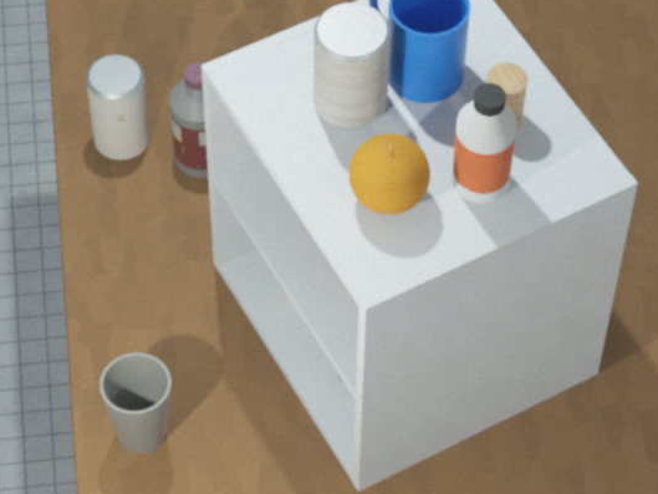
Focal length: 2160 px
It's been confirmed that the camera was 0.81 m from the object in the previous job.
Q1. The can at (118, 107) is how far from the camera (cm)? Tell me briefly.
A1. Maybe 248 cm.

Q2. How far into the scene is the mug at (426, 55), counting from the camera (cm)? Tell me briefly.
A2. Looks like 210 cm.

